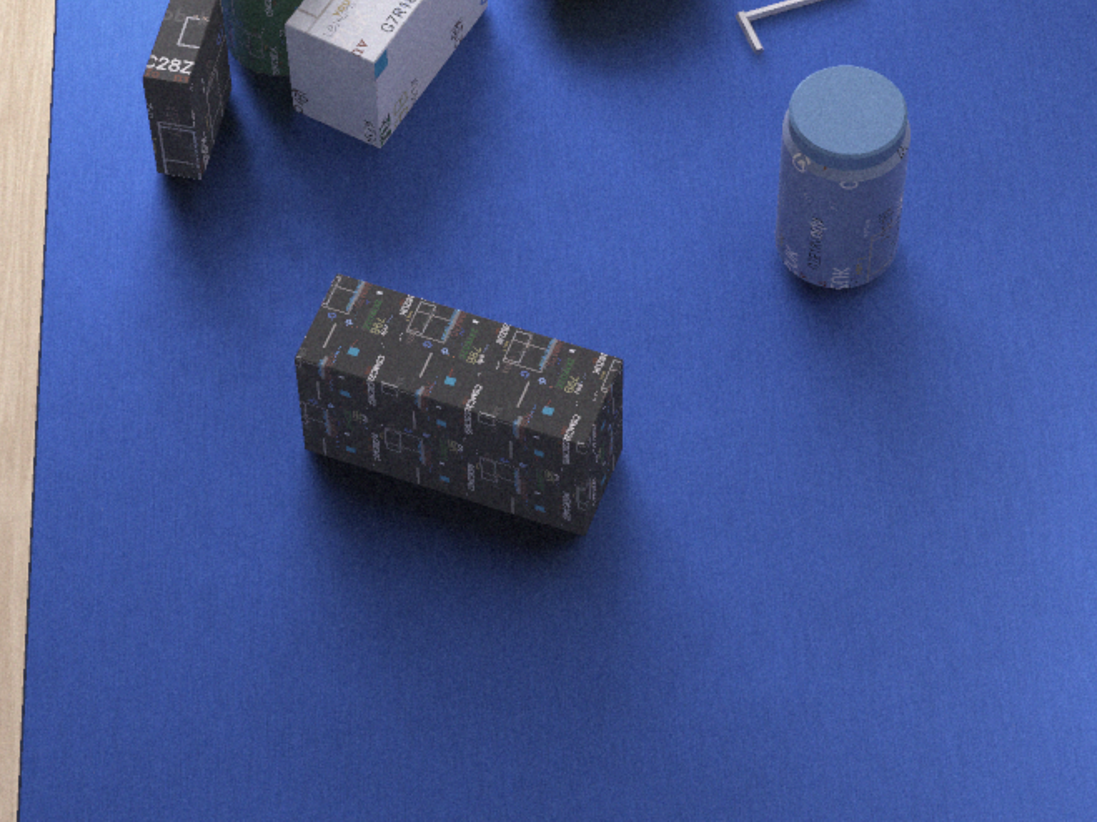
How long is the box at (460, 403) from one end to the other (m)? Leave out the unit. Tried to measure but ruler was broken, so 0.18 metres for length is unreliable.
0.19
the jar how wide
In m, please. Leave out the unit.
0.07
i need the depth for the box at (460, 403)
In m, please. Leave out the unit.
1.97
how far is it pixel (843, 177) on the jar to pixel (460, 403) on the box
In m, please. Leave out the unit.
0.26
